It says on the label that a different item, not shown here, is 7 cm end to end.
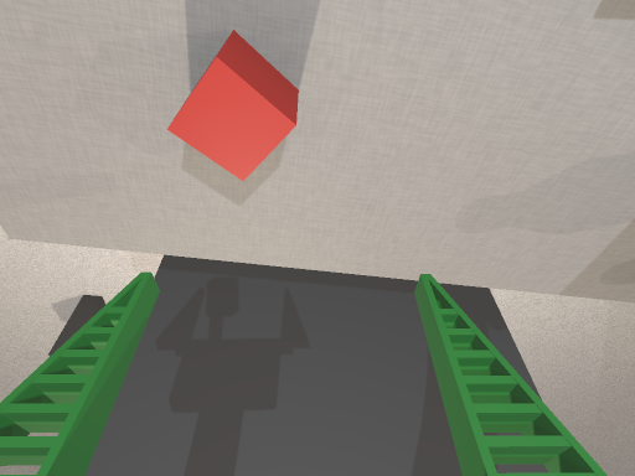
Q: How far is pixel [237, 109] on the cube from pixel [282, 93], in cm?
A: 2.9 centimetres
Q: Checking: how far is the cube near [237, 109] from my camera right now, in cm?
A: 16.1 centimetres
